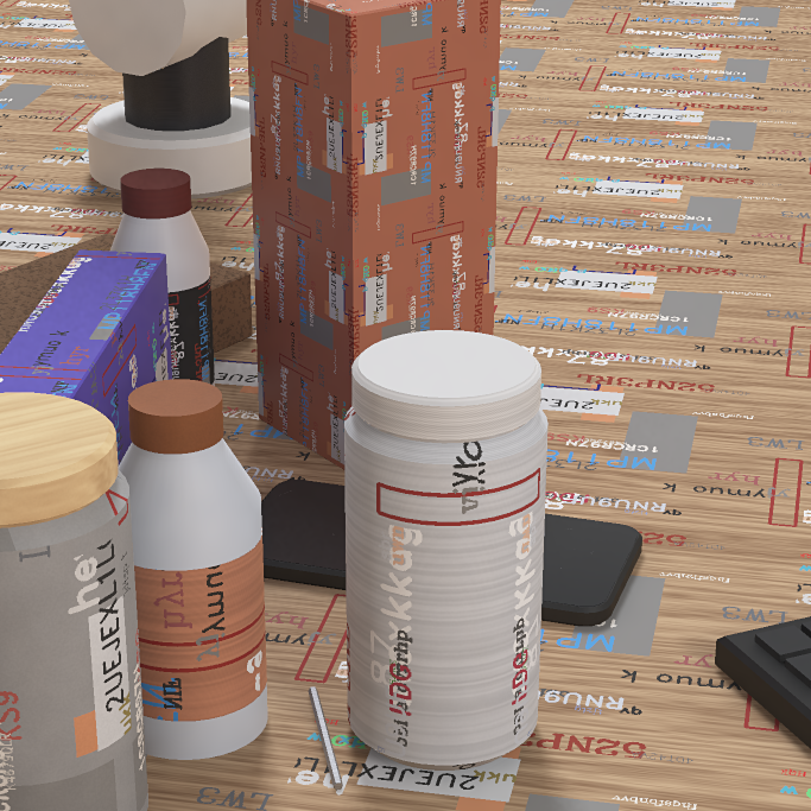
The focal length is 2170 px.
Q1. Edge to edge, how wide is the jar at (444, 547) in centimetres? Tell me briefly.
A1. Close to 6.3 centimeters.

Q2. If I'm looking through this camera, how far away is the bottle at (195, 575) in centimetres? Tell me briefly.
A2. Roughly 69.1 centimeters.

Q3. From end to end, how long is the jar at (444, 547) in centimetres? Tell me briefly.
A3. About 14.2 centimeters.

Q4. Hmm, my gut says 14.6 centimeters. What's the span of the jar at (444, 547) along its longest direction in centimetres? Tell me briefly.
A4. close to 14.2 centimeters

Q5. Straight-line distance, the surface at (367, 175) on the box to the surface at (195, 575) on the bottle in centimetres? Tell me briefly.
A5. 23.6 centimeters or so.

